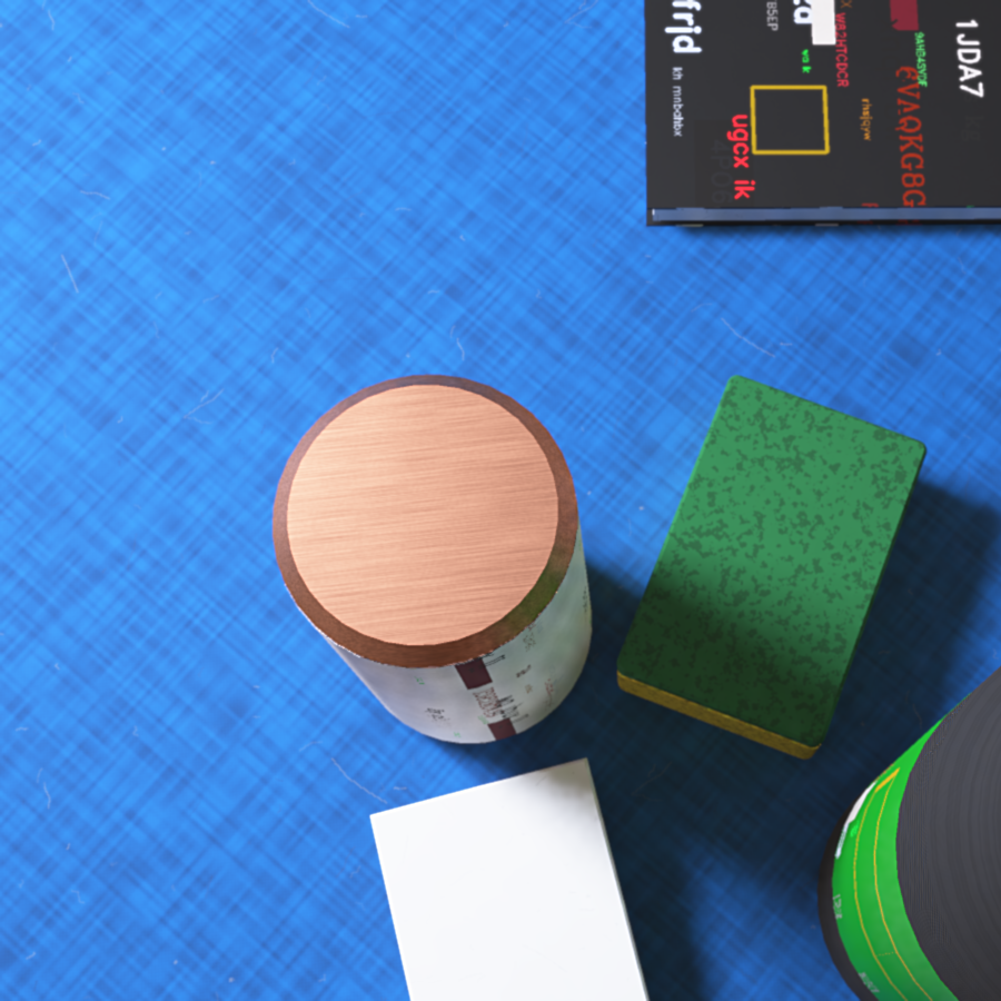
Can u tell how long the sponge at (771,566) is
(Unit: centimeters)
9.2 cm
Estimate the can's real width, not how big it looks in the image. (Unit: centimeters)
6.4 cm
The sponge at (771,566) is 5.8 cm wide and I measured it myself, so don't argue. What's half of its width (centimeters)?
2.9 cm
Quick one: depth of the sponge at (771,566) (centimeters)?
46.6 cm
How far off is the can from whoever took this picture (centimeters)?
37.1 cm
